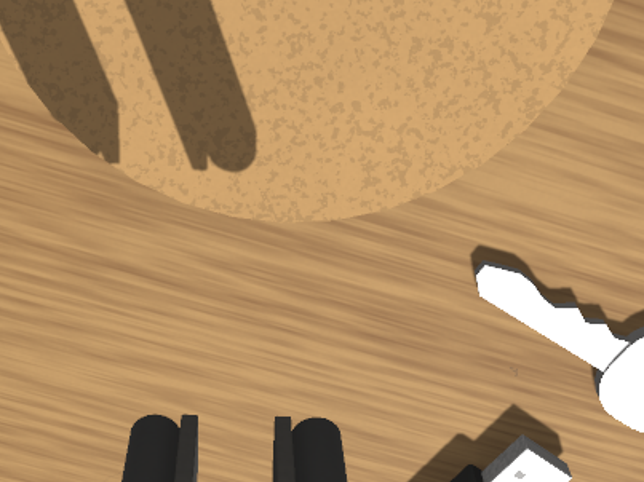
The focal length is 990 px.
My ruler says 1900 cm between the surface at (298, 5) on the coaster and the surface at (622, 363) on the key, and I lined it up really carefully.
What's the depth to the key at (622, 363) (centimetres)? roughly 18.5 cm
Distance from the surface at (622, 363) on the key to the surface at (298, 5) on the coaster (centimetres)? I think there's been a mix-up: it looks like 8.9 cm, not 1900 cm.
